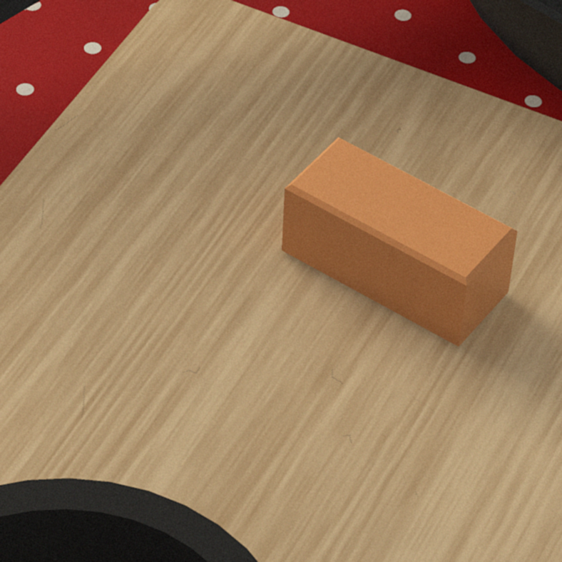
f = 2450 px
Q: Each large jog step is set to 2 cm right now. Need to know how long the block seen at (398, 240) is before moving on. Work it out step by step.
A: Distance ≈ 58.0 cm
Edges: (291, 182), (503, 297)
Span in pixels = √((503 - 291)² + (297 - 182)²) = 241 px
Physical span = distance · span in pixels / focal length = 58.0 · 241 / 2450 = 5.7 cm
